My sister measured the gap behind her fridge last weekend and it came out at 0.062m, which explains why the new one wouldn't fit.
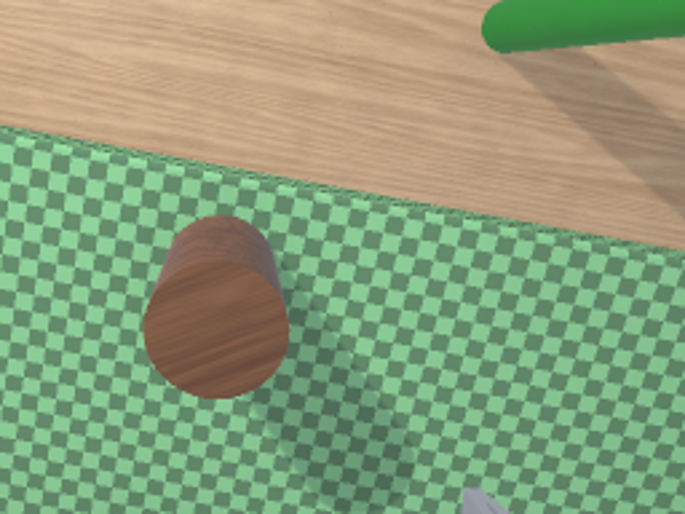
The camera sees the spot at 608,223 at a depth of 1.272m.
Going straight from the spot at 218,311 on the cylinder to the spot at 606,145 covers 1.158m.
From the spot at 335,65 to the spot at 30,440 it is 0.934m.
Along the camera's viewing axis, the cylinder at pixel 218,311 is 0.203m out.
